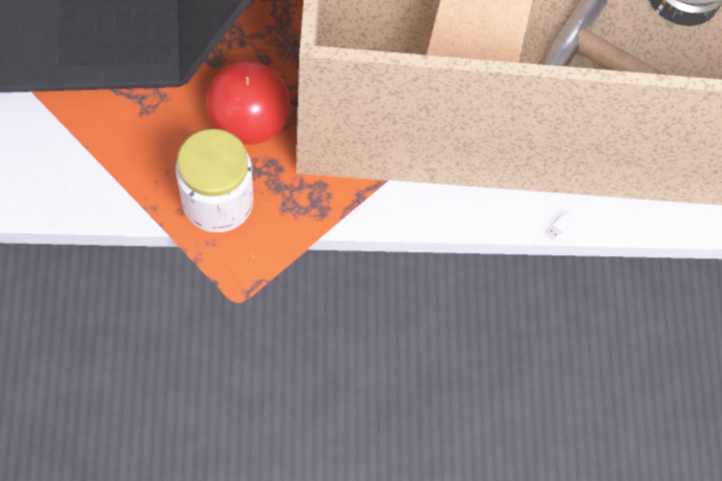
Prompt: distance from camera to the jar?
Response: 104 centimeters

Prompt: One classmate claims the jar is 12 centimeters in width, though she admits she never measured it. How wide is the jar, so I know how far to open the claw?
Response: 6.7 centimeters

